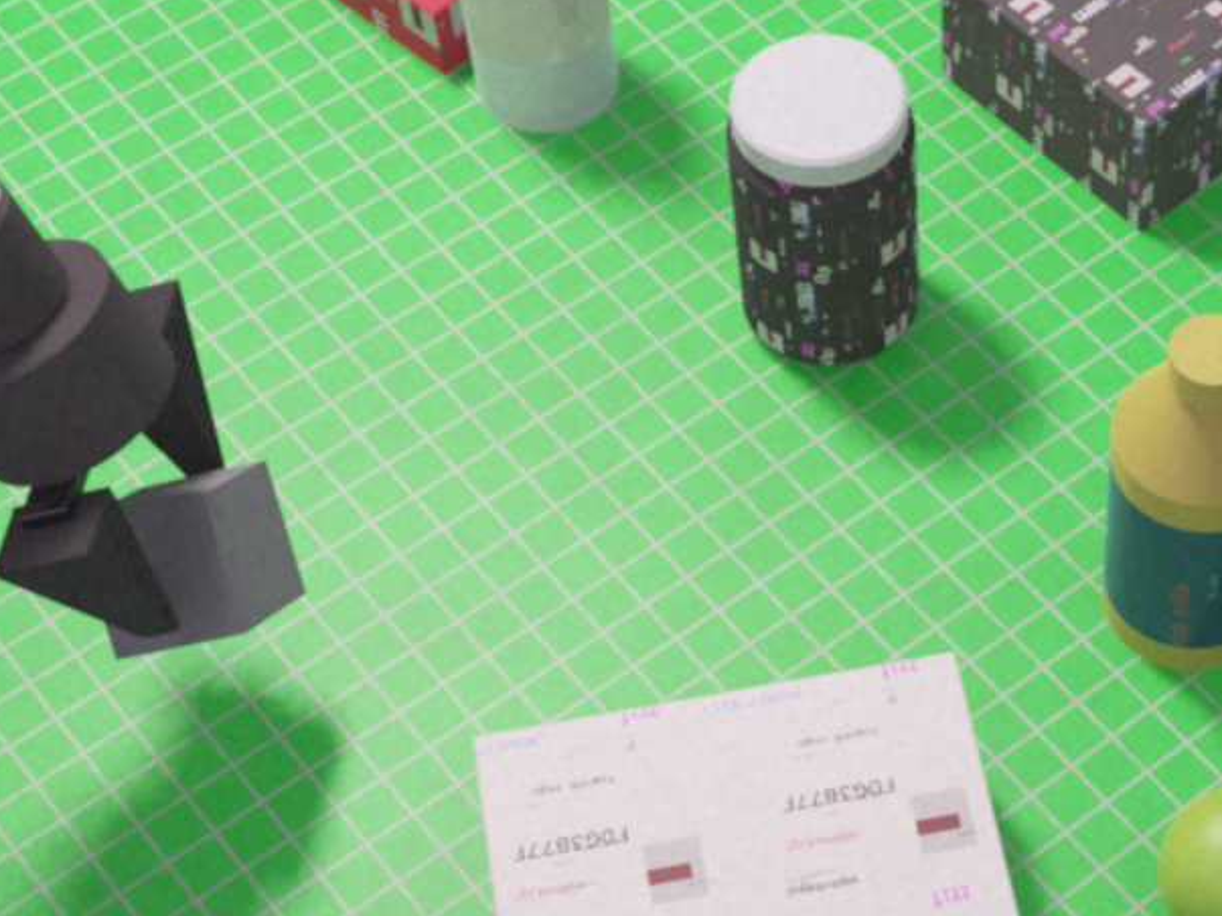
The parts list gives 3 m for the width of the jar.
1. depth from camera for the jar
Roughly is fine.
approx. 45 in
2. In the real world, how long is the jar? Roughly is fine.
approx. 5 in
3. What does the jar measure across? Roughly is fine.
About 3 in, going by the photo. Is 3 m a typo?
